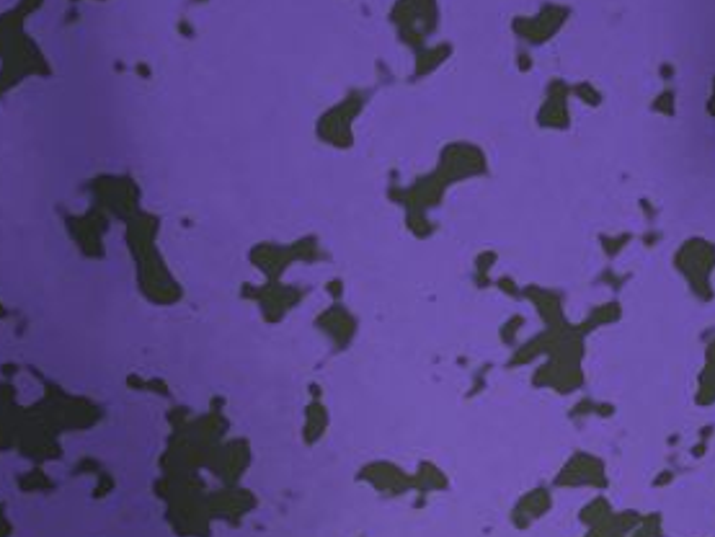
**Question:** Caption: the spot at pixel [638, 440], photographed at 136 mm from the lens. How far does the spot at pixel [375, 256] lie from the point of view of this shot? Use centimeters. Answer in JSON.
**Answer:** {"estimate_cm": 12.9}

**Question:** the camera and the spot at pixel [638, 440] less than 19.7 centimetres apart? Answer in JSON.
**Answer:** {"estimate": true}

